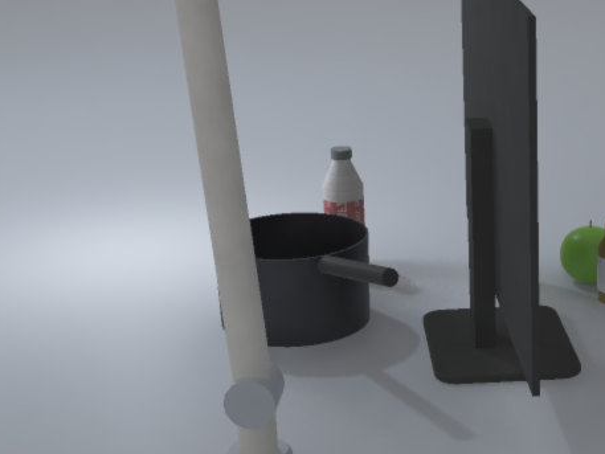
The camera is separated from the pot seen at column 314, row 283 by 179cm.
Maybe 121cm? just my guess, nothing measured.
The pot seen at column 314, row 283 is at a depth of 179cm.
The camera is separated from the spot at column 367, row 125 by 292cm.
